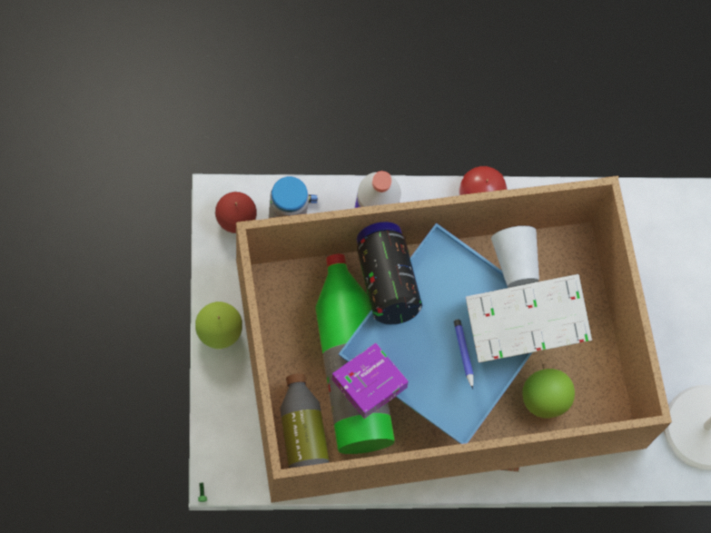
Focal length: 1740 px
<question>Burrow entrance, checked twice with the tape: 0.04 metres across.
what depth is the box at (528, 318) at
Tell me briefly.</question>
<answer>I'd estimate 2.61 metres.</answer>
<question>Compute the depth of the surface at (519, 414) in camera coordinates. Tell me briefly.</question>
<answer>I'd estimate 2.75 metres.</answer>
